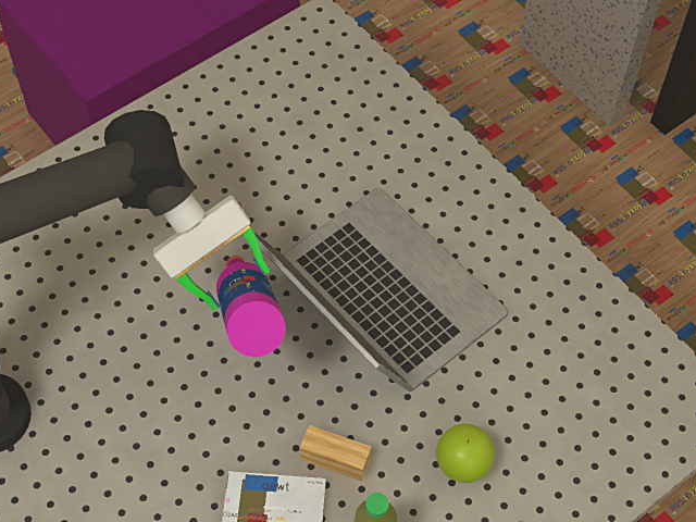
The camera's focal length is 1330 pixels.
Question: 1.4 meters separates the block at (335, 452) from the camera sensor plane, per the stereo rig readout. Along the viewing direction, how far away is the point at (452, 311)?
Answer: 1.52 meters

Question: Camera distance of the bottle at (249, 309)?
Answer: 1.26 meters

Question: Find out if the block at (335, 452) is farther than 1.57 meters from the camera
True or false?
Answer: false

